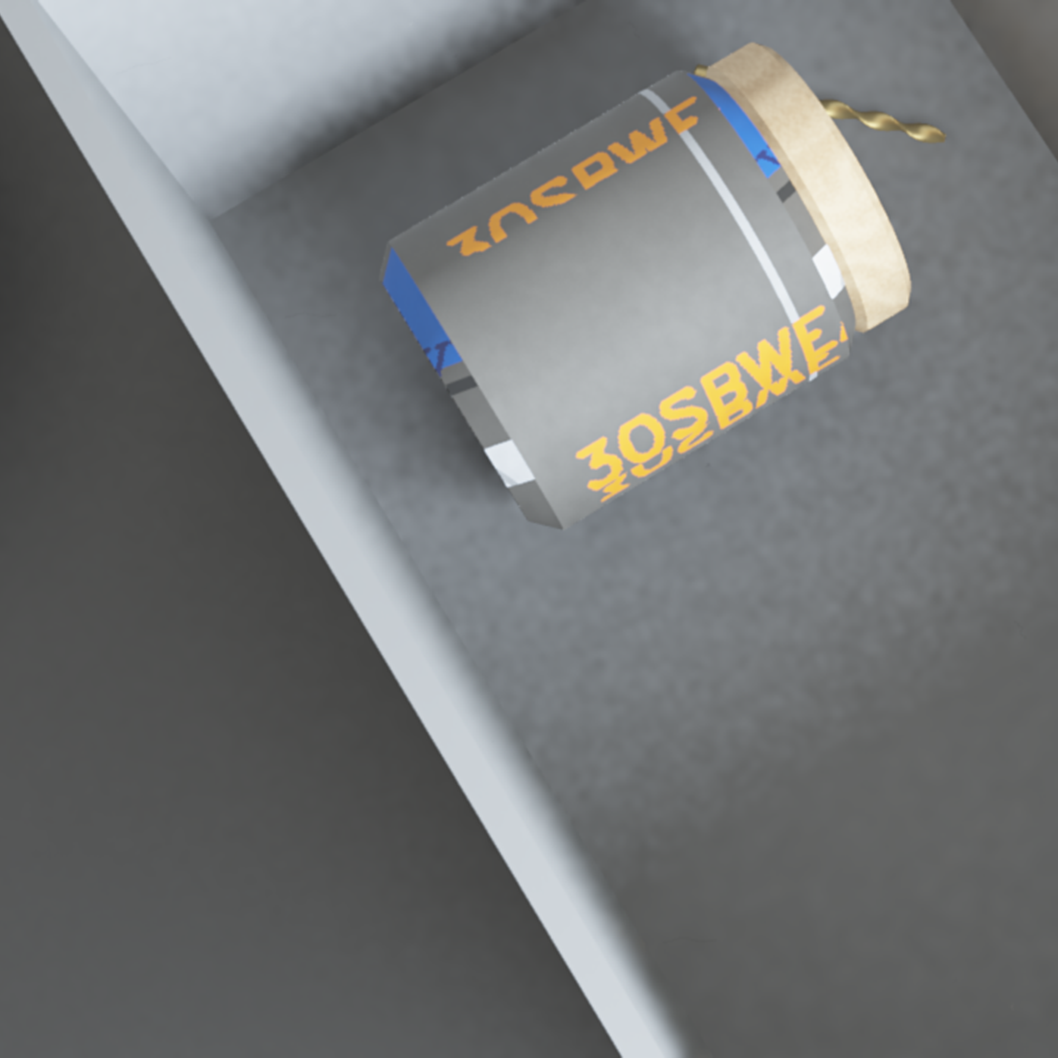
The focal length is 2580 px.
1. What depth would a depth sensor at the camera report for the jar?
560 millimeters from the camera.
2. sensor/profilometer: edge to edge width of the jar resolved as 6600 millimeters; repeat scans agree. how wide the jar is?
About 103 millimeters, going by the photo. Is 6600 millimeters a typo?
